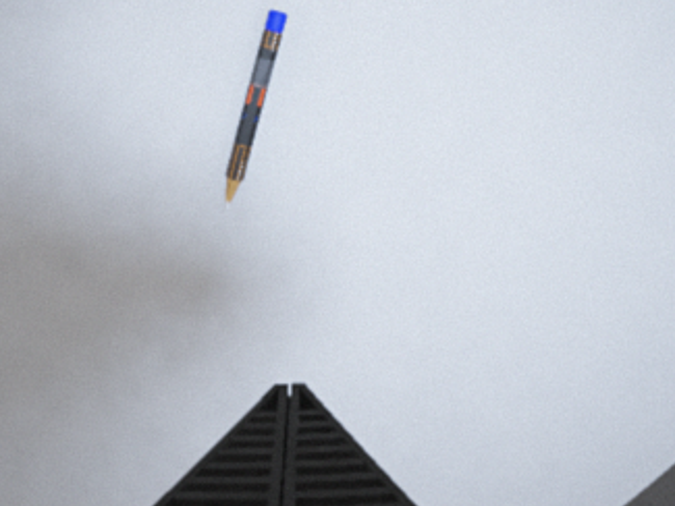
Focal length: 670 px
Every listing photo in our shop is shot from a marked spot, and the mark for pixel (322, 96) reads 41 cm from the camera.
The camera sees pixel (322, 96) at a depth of 41 cm.
